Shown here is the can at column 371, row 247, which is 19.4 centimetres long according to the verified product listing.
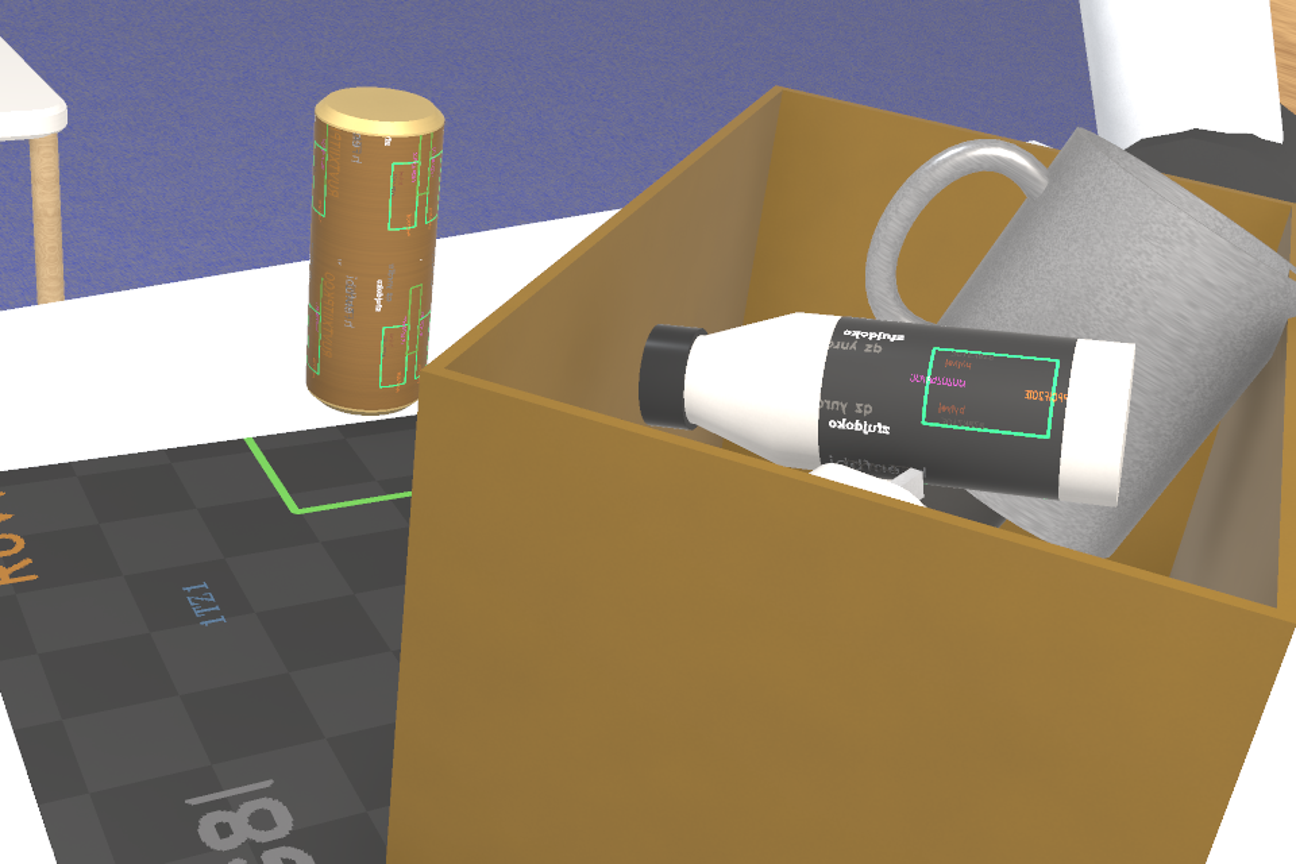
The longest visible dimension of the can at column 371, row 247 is 19.4 centimetres.
